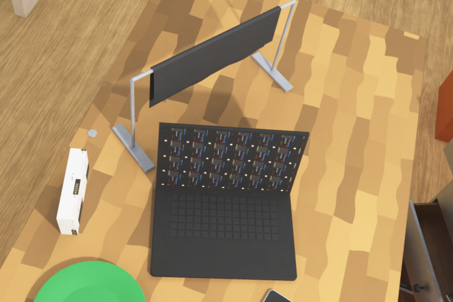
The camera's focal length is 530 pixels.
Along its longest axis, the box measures 0.2 metres.
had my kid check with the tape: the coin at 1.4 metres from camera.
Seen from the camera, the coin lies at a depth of 1.4 metres.
